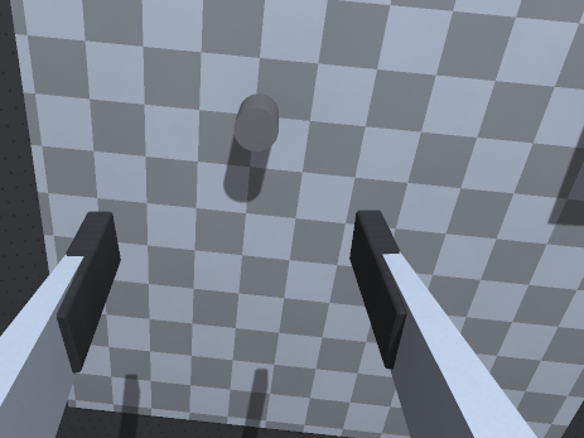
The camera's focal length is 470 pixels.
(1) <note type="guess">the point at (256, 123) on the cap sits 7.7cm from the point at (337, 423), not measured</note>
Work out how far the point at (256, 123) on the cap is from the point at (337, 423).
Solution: about 22.8cm
